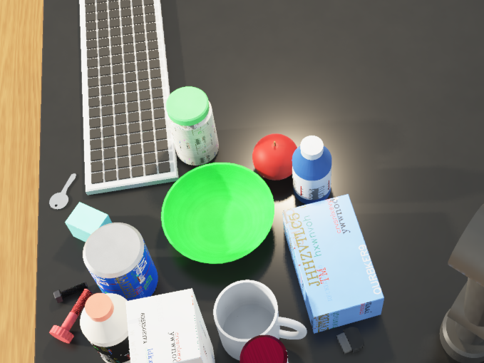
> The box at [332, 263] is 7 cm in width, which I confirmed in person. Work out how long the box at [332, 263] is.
About 11.9 cm
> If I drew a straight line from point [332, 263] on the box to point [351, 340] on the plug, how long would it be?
About 7.4 cm
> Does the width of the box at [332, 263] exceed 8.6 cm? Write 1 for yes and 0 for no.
0
